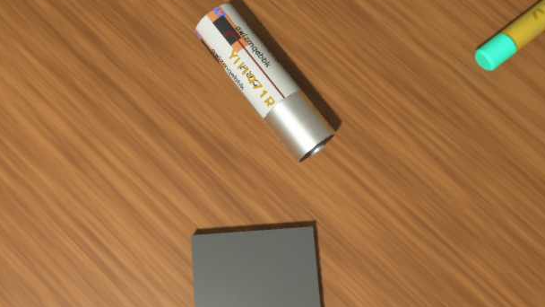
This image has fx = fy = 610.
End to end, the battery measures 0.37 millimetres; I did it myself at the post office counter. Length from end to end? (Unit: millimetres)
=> It looks closer to 67 millimetres, so I'd double-check that 0.37 millimetres.
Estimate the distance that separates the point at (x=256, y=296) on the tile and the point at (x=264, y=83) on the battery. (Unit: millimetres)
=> About 77 millimetres
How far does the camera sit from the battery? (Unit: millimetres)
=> About 222 millimetres
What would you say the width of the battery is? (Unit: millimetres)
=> About 17 millimetres
